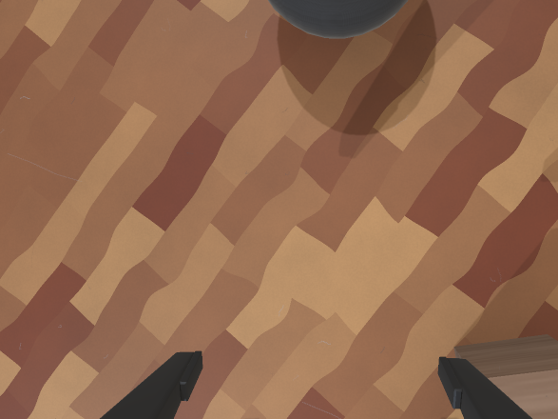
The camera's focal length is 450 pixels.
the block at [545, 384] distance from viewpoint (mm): 151
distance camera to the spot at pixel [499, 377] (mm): 154
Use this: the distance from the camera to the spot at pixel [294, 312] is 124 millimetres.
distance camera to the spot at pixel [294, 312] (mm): 124
